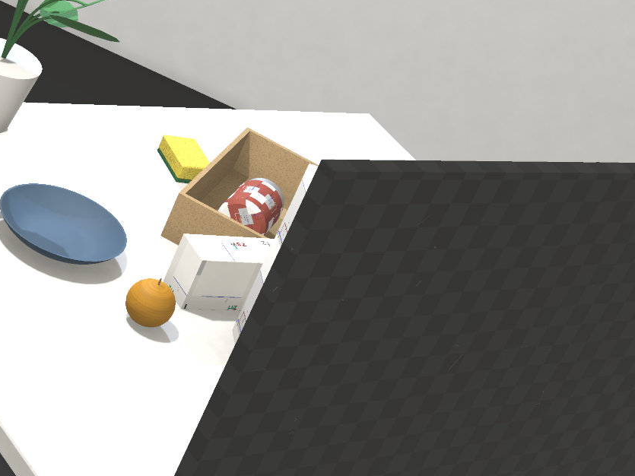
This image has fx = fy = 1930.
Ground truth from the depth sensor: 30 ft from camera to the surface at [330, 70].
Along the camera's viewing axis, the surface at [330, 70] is 30 ft out.
